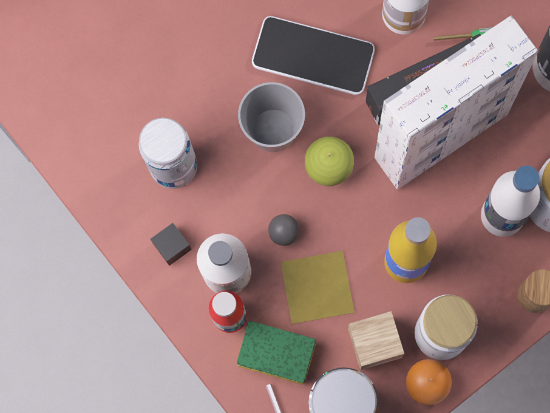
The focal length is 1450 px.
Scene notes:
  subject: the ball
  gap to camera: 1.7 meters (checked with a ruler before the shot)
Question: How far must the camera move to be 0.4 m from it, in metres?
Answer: 1.3 m

